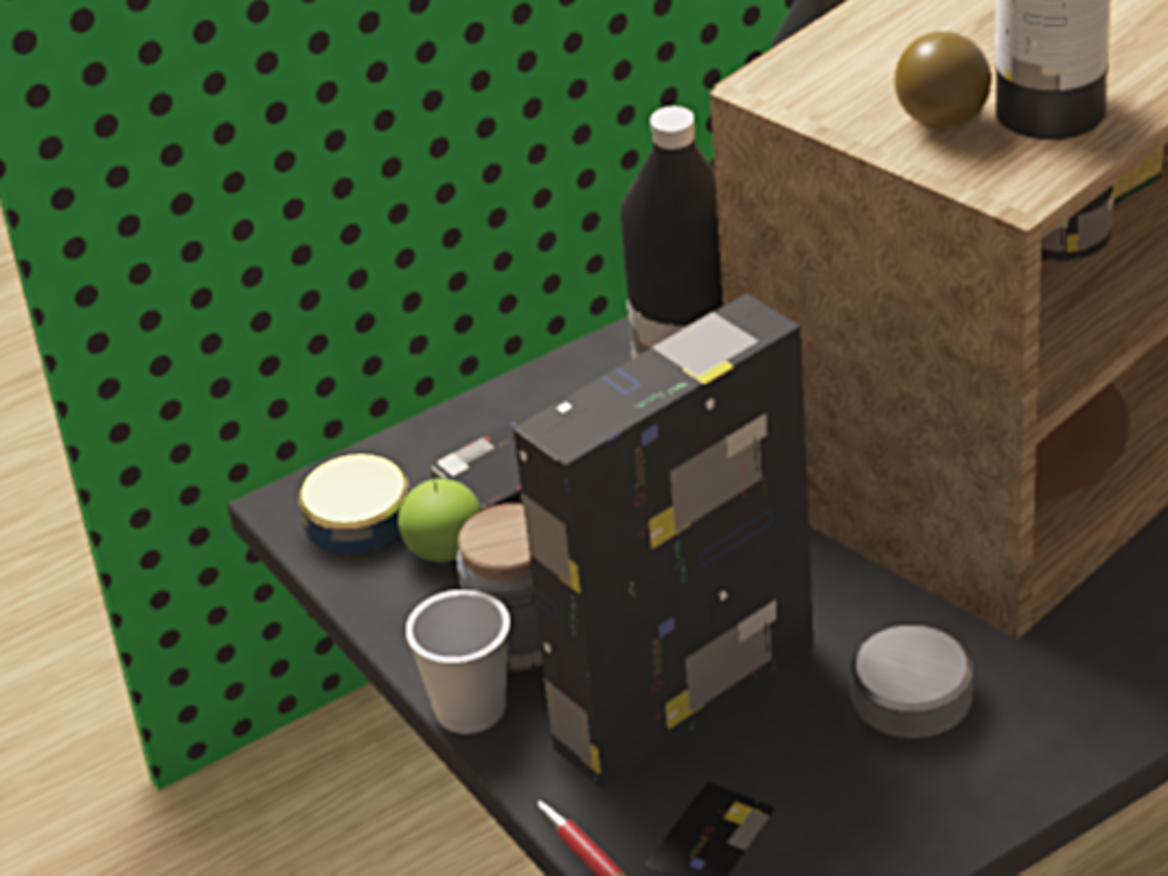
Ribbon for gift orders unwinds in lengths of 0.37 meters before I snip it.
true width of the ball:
0.06 meters
